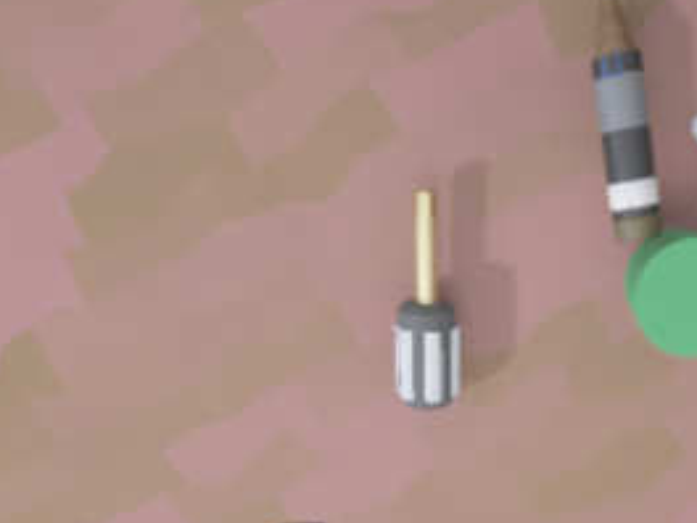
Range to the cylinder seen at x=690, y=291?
9.1 inches
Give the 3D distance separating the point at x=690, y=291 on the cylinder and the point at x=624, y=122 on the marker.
2.6 inches
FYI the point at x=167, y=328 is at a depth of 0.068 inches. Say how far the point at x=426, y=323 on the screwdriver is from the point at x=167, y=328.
4.8 inches
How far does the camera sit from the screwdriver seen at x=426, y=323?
11 inches
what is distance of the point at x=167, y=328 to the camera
About 13.3 inches, going by the photo. Is 0.068 inches a typo?
